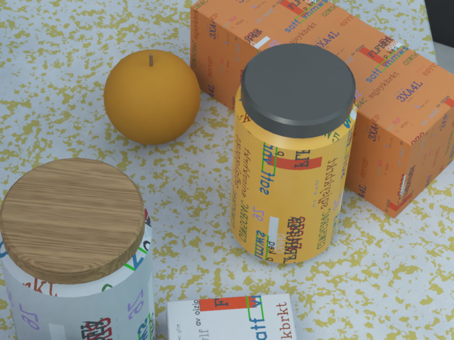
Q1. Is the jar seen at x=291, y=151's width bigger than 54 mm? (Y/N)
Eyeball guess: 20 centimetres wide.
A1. Y

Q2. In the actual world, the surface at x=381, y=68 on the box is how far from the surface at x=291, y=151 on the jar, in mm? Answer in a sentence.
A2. As the crow flies, the surface at x=381, y=68 on the box to the surface at x=291, y=151 on the jar is 135 mm.

